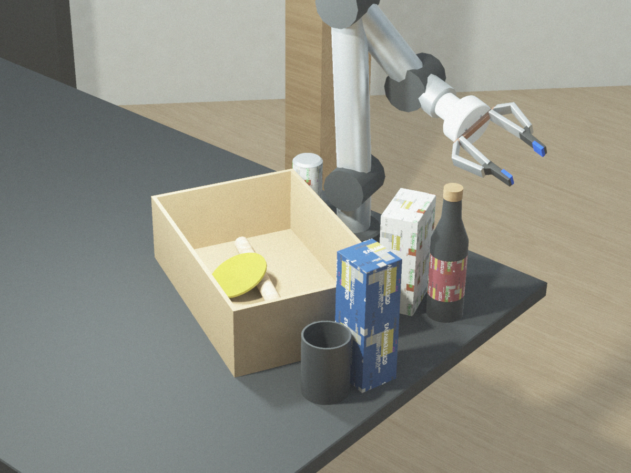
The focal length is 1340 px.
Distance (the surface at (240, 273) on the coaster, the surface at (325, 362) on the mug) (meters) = 0.3
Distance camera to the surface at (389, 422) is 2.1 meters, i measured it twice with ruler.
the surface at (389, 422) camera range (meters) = 2.1
